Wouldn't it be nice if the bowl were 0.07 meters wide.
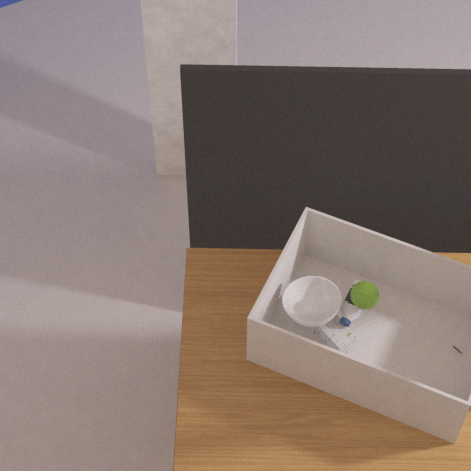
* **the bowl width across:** 0.15 meters
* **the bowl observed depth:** 2.88 meters
